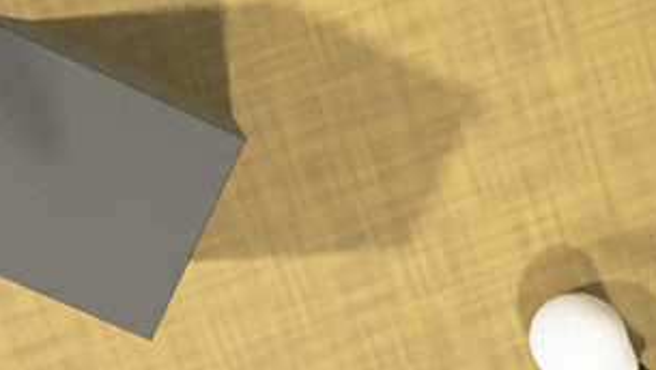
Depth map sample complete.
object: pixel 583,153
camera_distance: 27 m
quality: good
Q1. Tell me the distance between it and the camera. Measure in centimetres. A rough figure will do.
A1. Roughly 27 cm. The 27 m figure must have the wrong number or unit.

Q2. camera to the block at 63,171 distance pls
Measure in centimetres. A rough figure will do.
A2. 18 cm.

